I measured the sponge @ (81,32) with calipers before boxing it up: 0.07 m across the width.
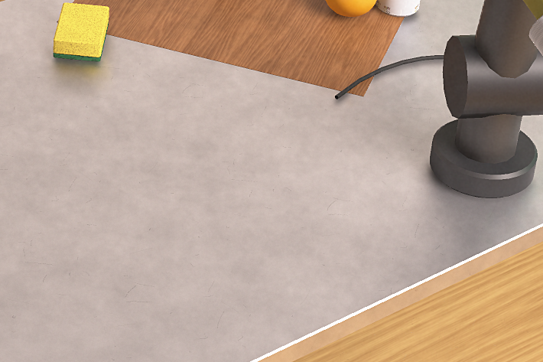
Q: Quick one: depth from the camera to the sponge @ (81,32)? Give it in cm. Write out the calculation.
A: Actual size ≈ 7.0 cm (your figure)
Opposite edges: (56, 29), (105, 34)
Apparent size = √((105 − 56)² + (34 − 29)²) = 49 px
Focal length ≈ 1910 px
Distance = focal length × actual size / apparent size = 1910 × 7.0 / 49 = 272.9 cm
